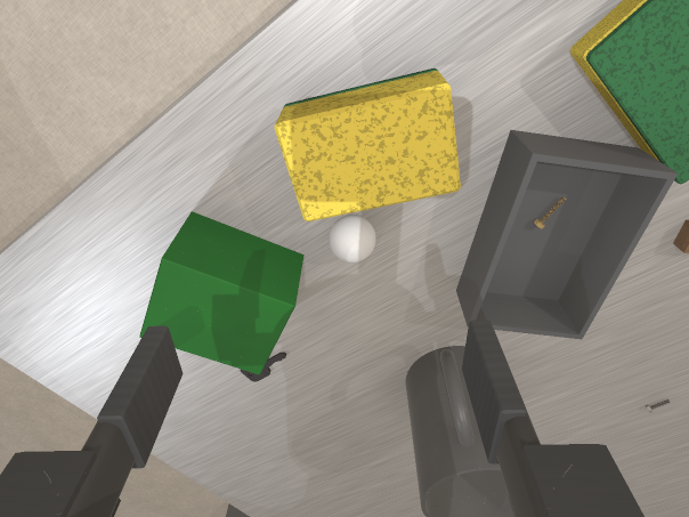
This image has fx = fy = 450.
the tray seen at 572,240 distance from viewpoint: 31 cm.
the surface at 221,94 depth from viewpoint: 26 cm.
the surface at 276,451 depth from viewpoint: 45 cm.
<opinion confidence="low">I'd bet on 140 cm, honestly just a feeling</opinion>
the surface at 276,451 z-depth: 45 cm.
